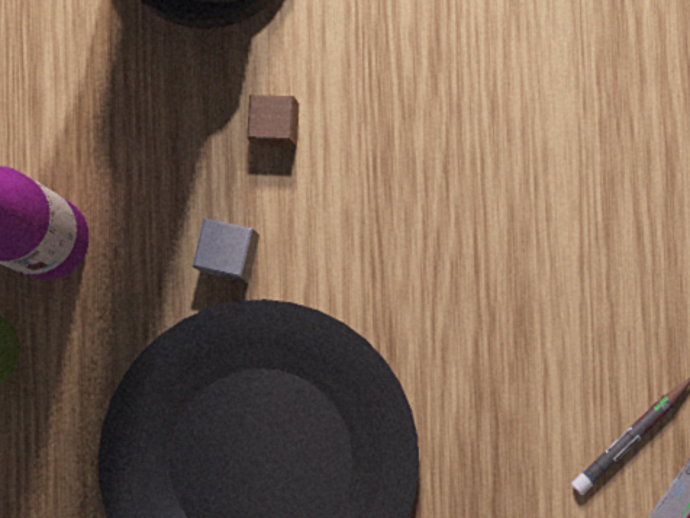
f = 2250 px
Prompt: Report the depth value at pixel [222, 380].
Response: 1.58 m

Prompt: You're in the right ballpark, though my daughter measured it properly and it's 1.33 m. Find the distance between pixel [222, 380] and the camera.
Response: 1.33 m

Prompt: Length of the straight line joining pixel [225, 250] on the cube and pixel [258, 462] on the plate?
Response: 0.13 m

